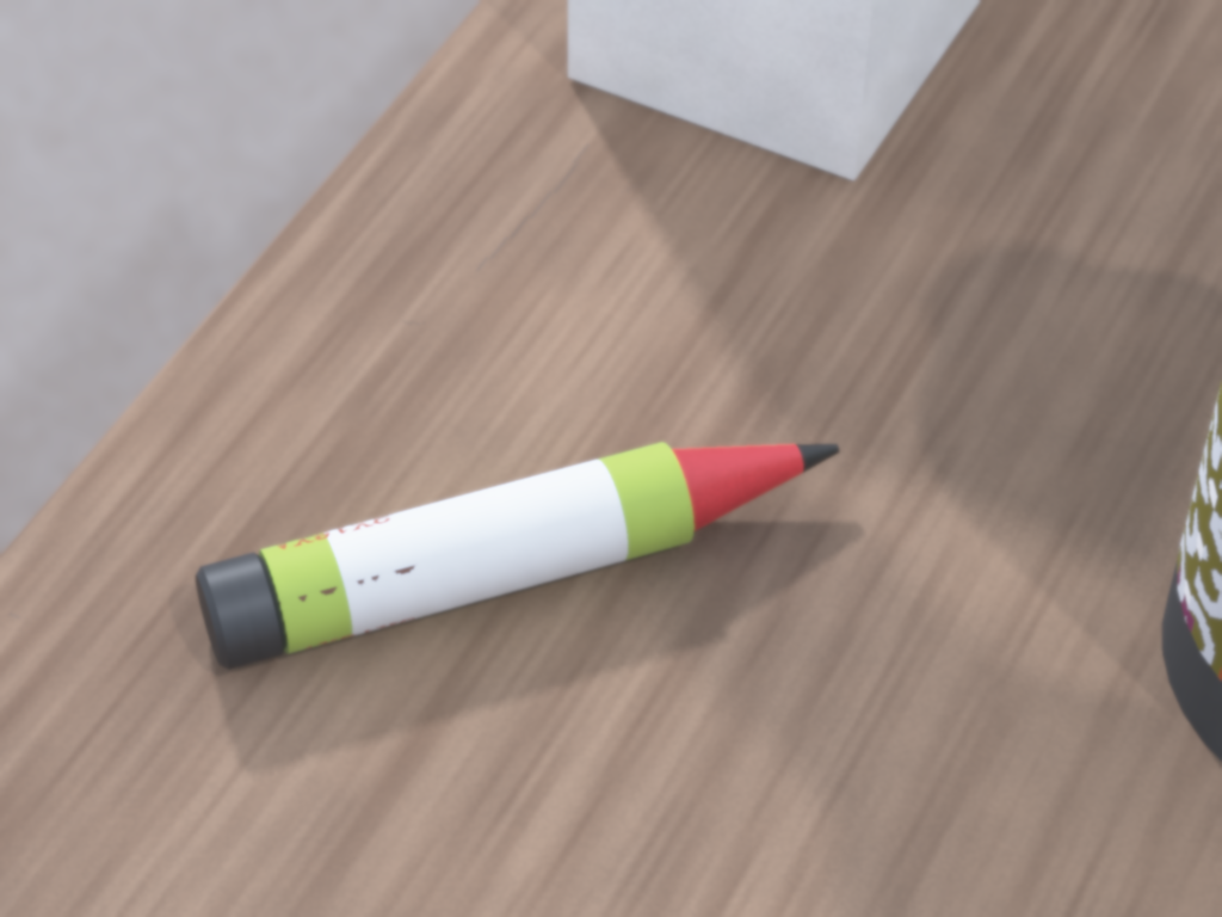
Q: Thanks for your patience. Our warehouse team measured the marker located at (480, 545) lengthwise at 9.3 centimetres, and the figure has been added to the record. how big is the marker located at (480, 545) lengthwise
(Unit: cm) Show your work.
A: Actual size = 9.3 cm (your figure)
No estimate is needed, so the answer is 9.3 cm.
